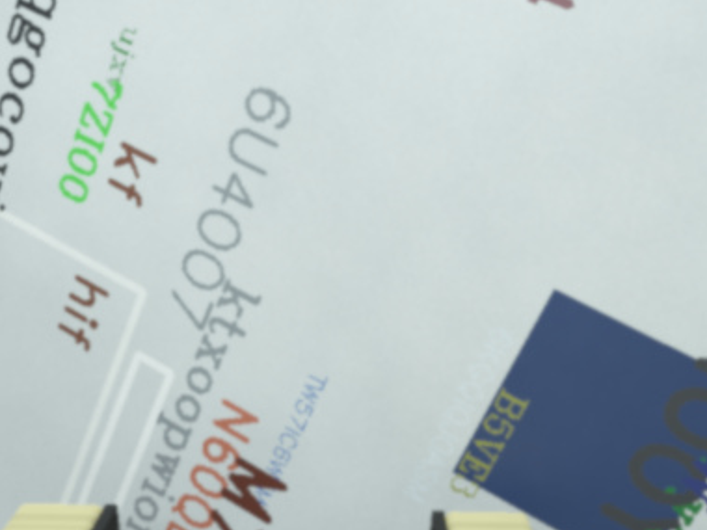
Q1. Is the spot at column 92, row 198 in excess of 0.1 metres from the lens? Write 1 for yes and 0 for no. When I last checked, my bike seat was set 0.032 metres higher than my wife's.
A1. 1

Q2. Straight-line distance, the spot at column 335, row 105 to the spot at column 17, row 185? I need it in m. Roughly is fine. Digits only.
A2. 0.06

